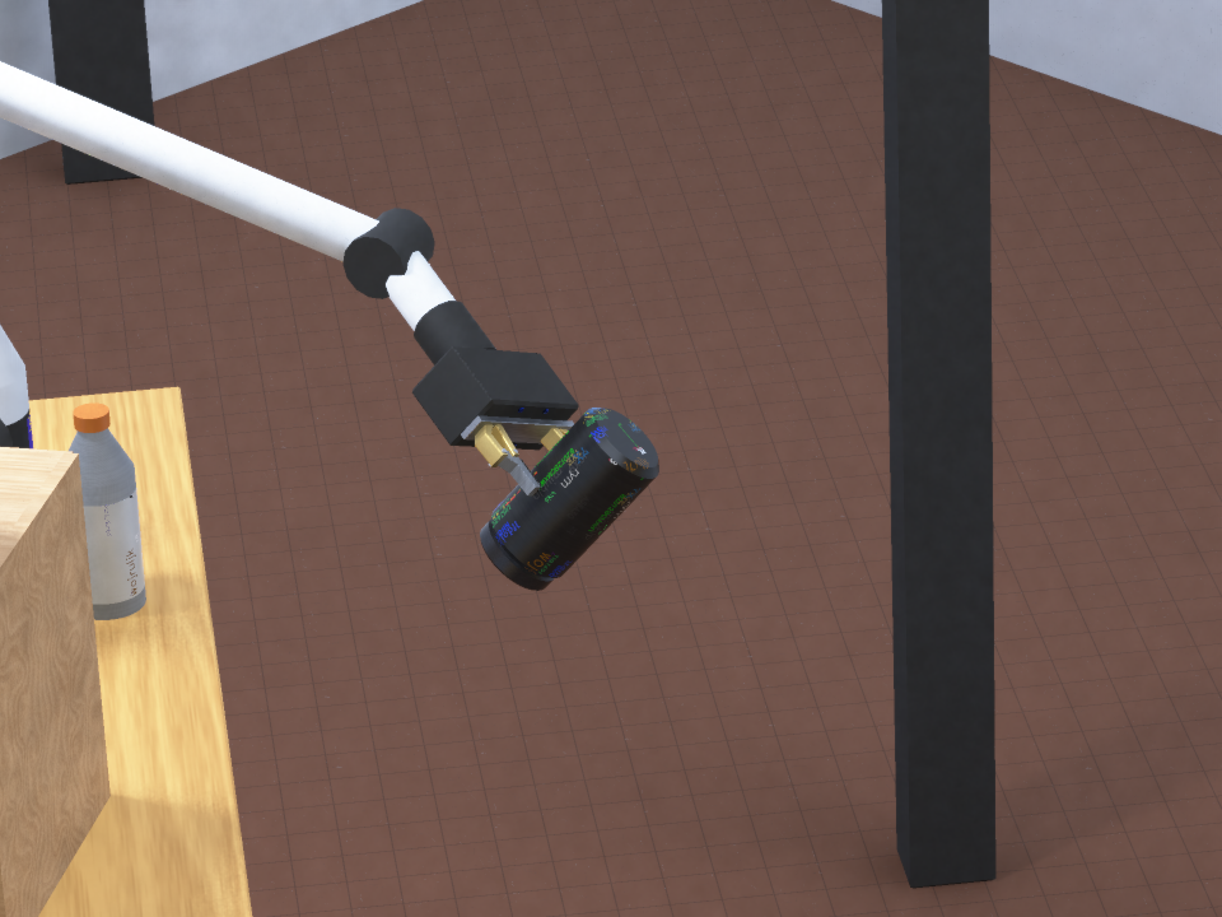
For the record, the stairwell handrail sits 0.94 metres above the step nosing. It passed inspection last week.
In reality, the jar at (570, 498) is 0.07 metres wide.
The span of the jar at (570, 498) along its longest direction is 0.15 metres.
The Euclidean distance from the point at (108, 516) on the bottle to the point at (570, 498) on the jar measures 0.51 metres.
